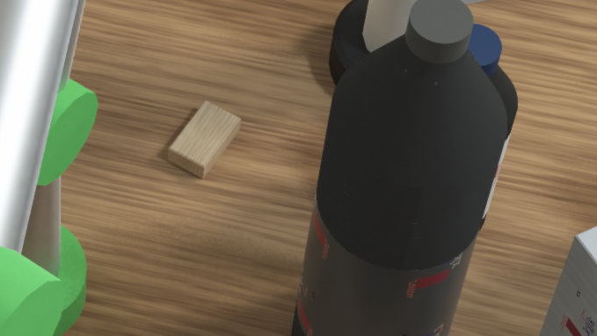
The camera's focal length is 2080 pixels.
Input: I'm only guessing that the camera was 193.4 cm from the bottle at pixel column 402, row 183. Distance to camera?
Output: 101.9 cm
